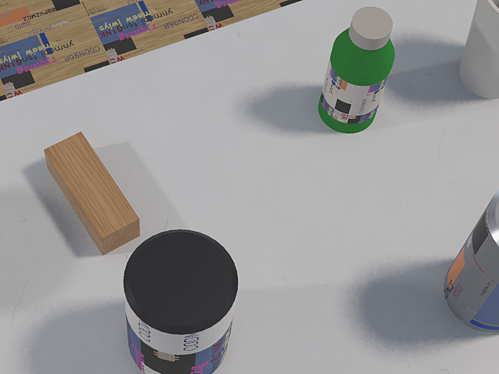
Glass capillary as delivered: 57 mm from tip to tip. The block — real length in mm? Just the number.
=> 95
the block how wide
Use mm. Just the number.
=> 38
